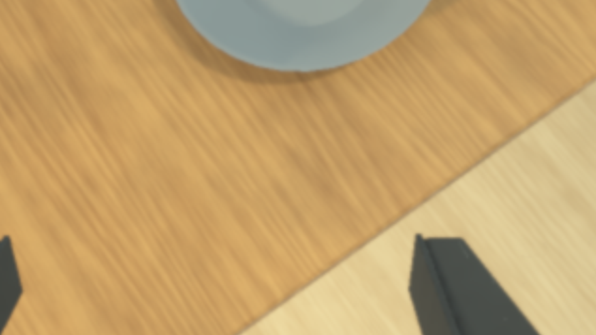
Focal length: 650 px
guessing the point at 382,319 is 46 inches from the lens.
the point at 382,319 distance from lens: 38.8 inches.
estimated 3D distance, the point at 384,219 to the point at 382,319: 26.8 inches.
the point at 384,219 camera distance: 13.5 inches.
